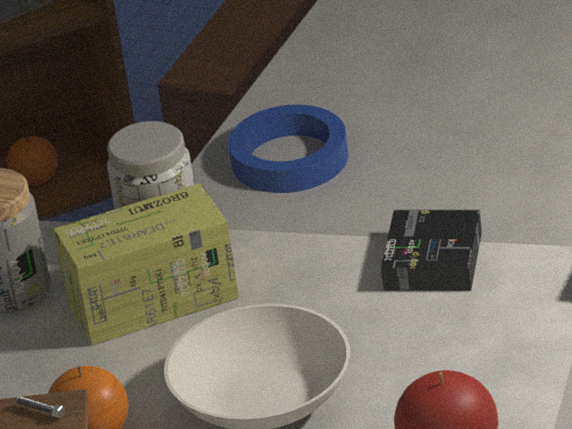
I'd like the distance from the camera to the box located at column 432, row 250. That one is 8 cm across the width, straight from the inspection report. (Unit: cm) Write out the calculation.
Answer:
True size = 8.0 cm (given)
Edge pixels: (385, 249), (478, 249)
Size in pixels = 478 - 385 = 93 px
Focal length ≈ 3160 px
Distance from the camera = focal length · true size / size in pixels = 3160 · 8.0 / 93 = 271.8 cm
